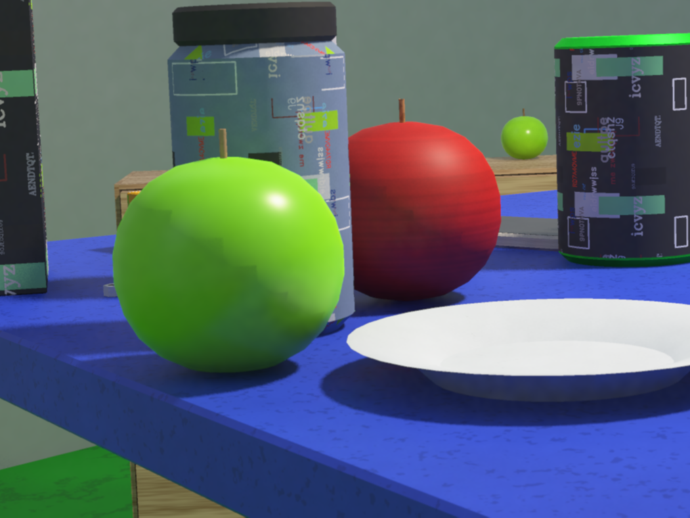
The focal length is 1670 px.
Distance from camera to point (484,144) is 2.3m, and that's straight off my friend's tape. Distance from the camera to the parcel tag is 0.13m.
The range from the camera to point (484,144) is 2.3m.
